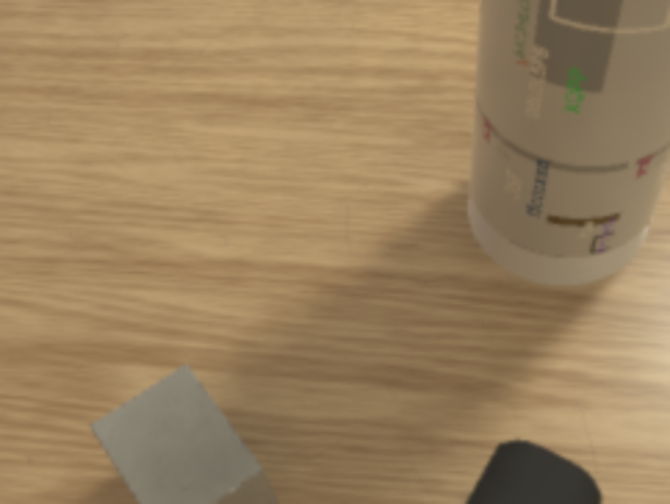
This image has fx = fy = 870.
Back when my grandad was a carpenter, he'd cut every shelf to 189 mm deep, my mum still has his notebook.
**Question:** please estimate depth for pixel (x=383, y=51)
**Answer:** It's about 324 mm away.

